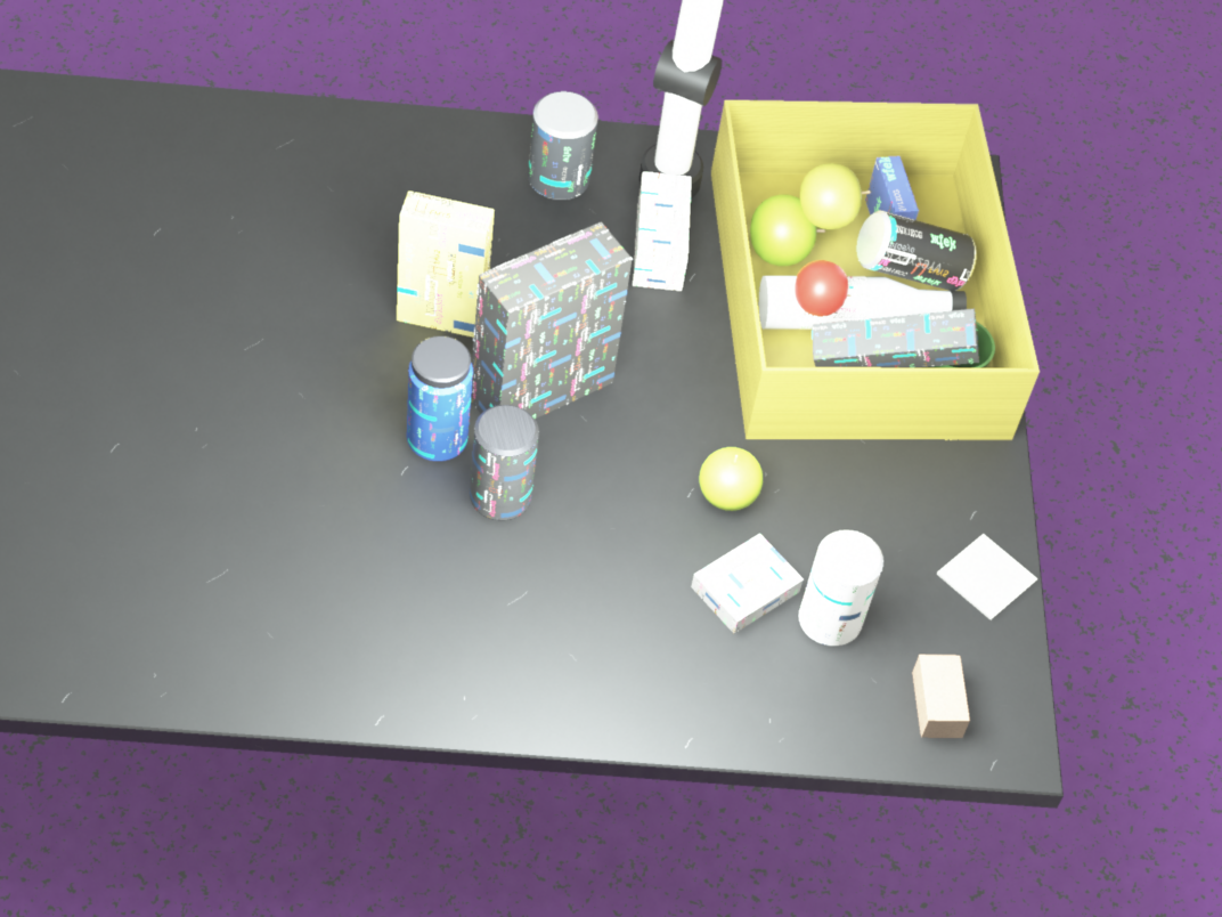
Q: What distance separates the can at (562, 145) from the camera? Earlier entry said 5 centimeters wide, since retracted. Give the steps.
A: Real size ≈ 7.1 cm
Edges: (531, 143), (593, 148)
Size in pixels = √((593 - 531)² + (148 - 143)²) = 62 px
Focal length ≈ 2250 px
Distance = focal length · real size / size in pixels = 2250 · 7.1 / 62 = 257.7 cm
